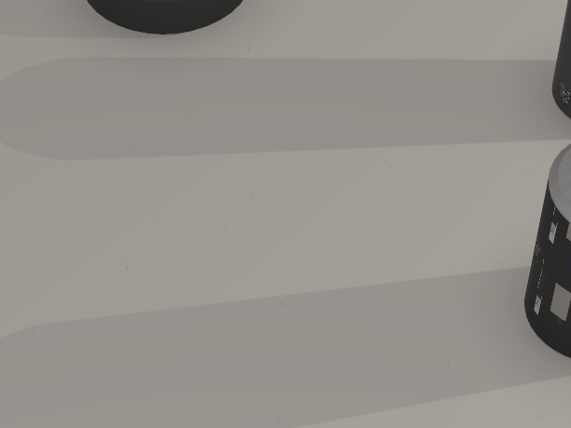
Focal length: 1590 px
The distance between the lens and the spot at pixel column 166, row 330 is 87 centimetres.
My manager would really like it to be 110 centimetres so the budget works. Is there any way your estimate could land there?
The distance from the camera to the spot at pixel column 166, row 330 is 87 centimetres.
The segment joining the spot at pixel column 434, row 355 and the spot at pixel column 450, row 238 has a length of 8 centimetres.
